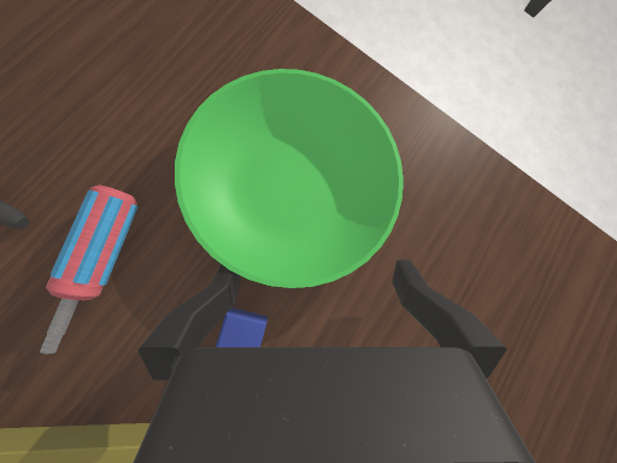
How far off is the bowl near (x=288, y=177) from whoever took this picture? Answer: 19 centimeters
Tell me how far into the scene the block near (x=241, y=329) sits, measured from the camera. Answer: 15.1 centimeters
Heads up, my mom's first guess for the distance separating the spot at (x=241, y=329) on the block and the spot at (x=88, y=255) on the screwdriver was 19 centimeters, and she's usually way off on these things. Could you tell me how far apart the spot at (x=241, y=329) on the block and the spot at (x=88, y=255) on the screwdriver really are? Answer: 9.4 centimeters
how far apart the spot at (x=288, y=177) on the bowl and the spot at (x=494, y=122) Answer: 133.1 centimeters
